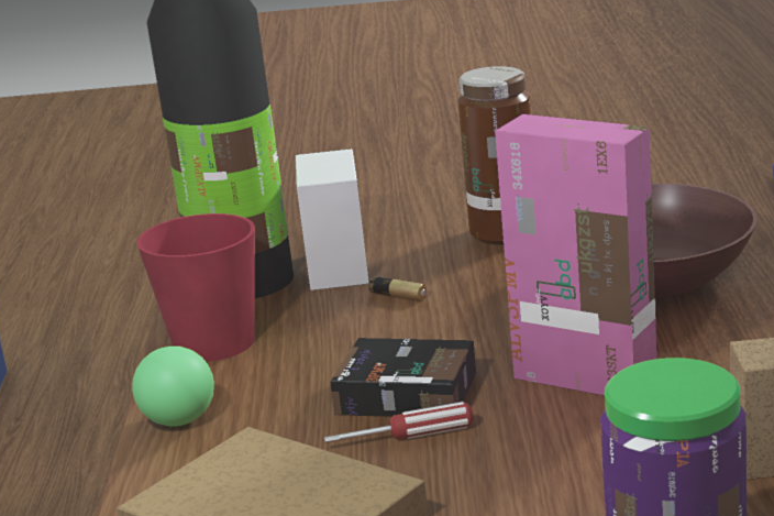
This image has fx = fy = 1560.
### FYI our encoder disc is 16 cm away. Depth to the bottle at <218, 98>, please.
approx. 124.5 cm

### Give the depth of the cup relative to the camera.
approx. 117.7 cm

